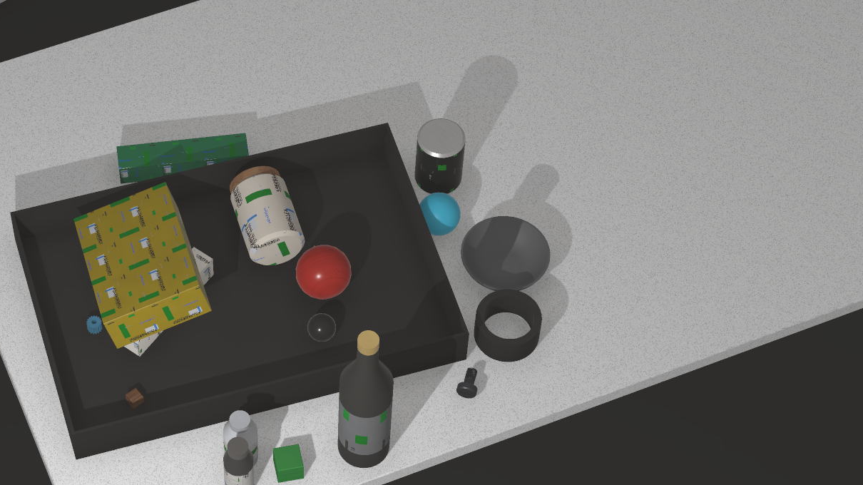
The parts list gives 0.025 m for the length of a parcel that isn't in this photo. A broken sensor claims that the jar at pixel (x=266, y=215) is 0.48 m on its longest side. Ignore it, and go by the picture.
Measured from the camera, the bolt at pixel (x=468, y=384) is 3.59 m away.
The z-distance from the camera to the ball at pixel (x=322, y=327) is 3.63 m.
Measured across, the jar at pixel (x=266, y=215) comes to 0.09 m.
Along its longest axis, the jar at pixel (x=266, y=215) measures 0.15 m.
